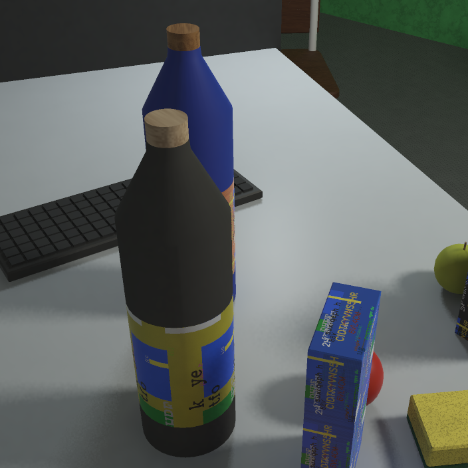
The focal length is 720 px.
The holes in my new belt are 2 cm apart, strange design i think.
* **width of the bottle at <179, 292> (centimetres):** 8
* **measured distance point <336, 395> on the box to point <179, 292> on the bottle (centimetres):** 14
